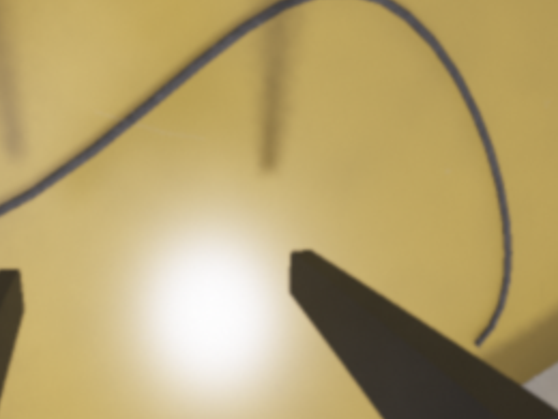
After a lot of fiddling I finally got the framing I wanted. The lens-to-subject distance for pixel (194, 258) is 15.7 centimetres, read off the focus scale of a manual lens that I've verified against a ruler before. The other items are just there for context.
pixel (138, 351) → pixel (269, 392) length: 5 centimetres
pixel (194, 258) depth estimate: 15.7 centimetres
